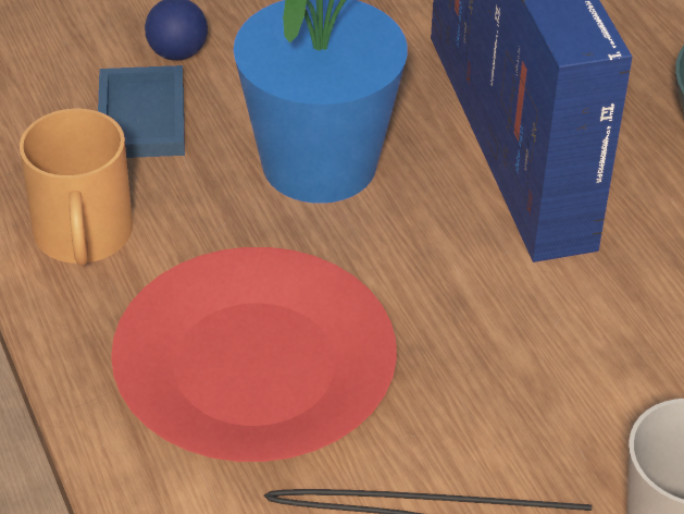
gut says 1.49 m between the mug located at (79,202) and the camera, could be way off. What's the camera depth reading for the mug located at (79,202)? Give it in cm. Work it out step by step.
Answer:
True span ≈ 12.3 cm
Endpoints: (66, 109), (90, 262)
Span in the image = √((90 - 66)² + (262 - 109)²) = 155 px
Focal length ≈ 1700 px
Distance = focal length × true span / span in the image = 1700 × 12.3 / 155 = 134.9 cm
